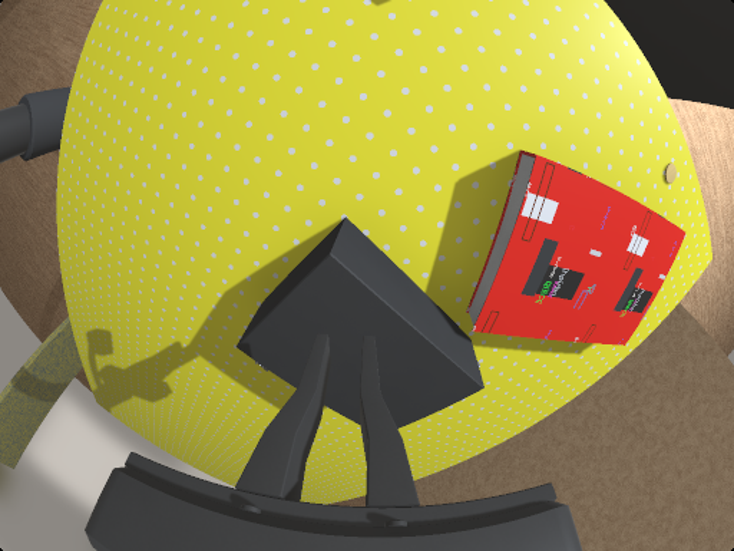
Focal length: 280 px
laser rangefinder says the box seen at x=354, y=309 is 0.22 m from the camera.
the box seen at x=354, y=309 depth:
0.22 m
